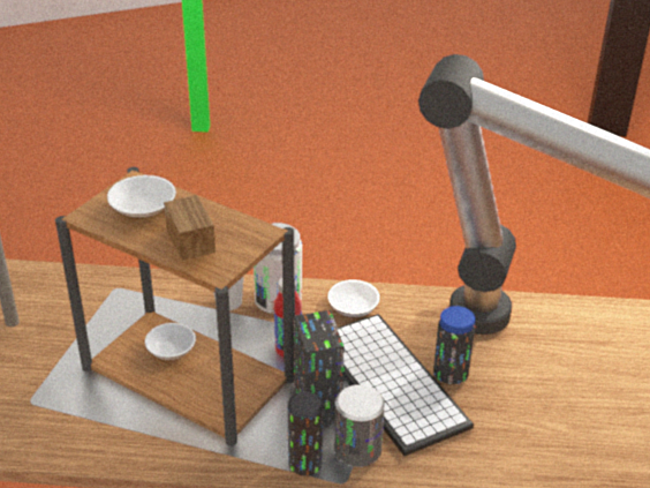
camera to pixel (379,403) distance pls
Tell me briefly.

Depth: 153 centimeters.

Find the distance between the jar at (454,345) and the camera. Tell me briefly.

166 centimeters or so.

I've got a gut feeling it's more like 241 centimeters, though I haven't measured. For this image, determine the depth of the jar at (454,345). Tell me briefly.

The camera is 166 centimeters from the jar at (454,345).

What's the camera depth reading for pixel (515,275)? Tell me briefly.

Approximately 329 centimeters.

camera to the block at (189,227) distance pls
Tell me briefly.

Its depth is about 146 centimeters.

